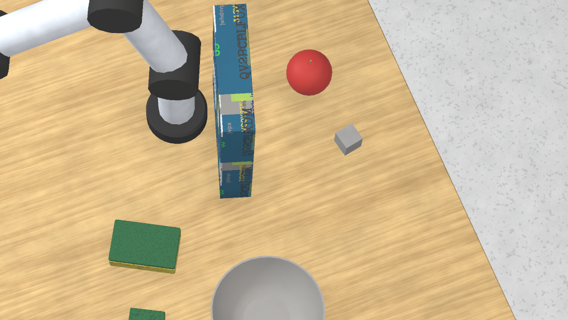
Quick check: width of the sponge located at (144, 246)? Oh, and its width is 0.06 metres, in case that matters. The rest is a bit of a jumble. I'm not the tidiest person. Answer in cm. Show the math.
Real span ≈ 6.0 cm (your figure)
There's nothing to calculate: the width is 6.0 cm.
